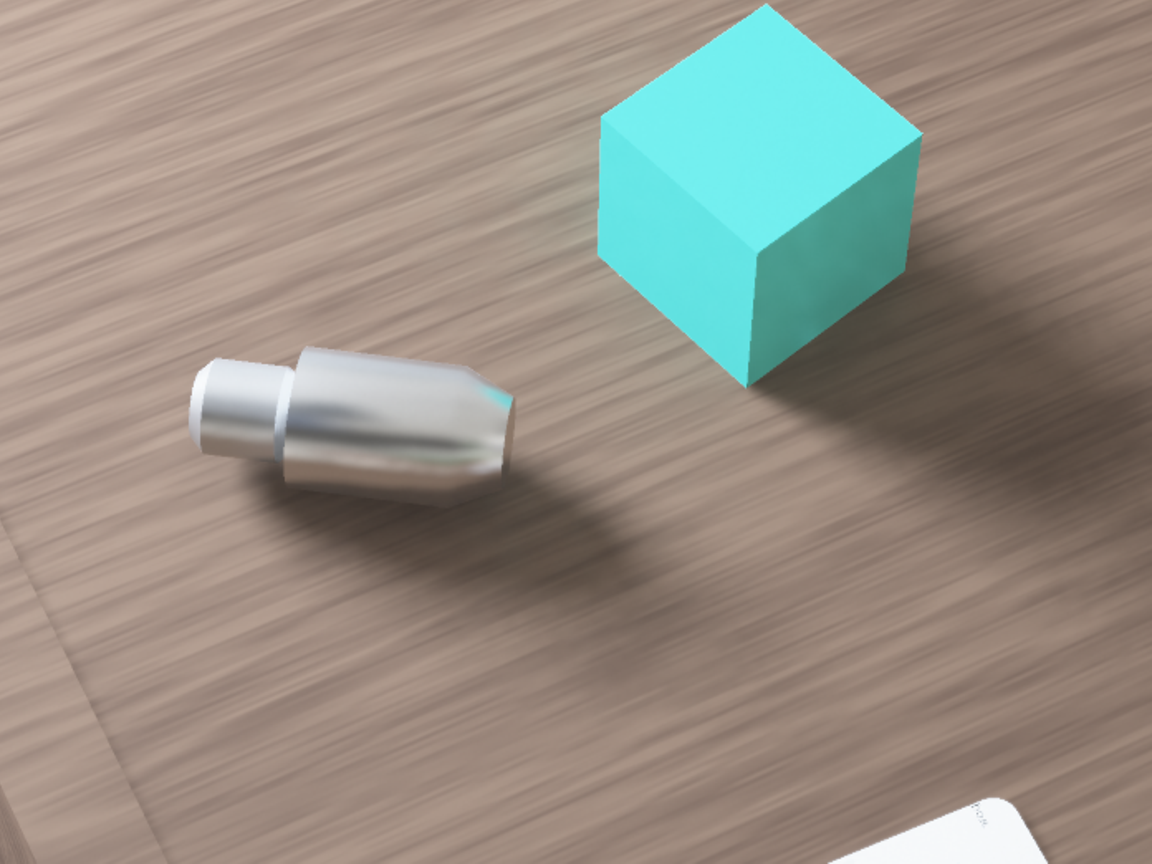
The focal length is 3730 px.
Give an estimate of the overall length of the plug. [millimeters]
It's about 44 millimeters long.
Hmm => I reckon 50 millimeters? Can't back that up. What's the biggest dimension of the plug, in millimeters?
Around 44 millimeters, longest side.
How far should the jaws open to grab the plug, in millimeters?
I'd estimate 19 millimeters.
